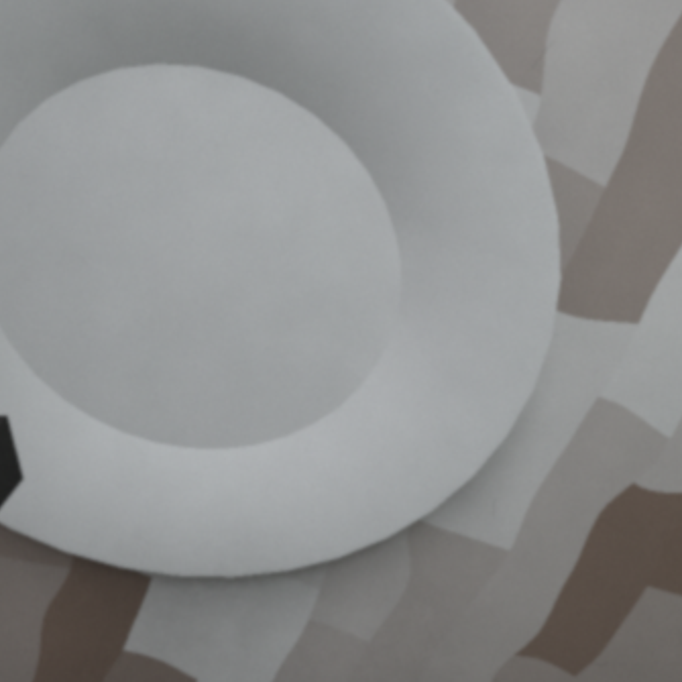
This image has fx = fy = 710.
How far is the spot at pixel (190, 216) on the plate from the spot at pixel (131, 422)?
roughly 3.2 inches
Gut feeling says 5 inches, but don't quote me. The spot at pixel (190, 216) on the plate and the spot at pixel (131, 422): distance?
roughly 3.2 inches
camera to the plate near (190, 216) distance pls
roughly 8.9 inches
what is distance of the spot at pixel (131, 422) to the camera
roughly 10.5 inches
